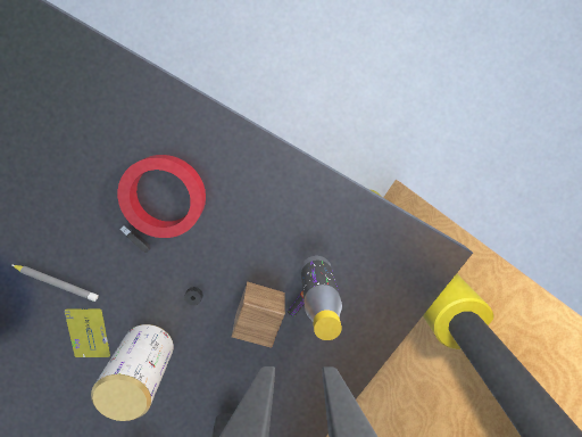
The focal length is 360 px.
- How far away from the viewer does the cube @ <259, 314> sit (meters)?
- 0.48m
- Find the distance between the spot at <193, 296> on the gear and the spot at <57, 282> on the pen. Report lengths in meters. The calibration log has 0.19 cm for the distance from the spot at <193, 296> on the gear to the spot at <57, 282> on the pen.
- Roughly 0.19m. The 0.19 cm figure must have the wrong number or unit.
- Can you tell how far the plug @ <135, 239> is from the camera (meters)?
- 0.49m
